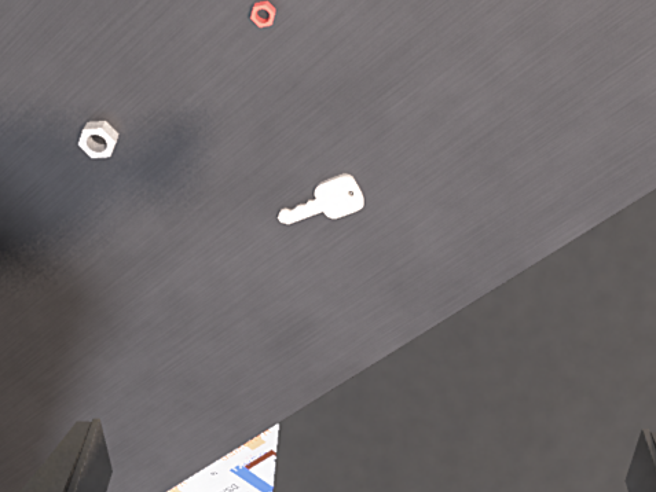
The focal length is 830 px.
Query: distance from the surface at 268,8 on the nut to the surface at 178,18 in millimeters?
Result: 44 millimeters
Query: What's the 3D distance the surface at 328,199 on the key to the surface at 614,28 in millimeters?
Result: 165 millimeters
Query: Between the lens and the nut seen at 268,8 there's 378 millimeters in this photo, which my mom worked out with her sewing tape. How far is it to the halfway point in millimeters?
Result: 189 millimeters
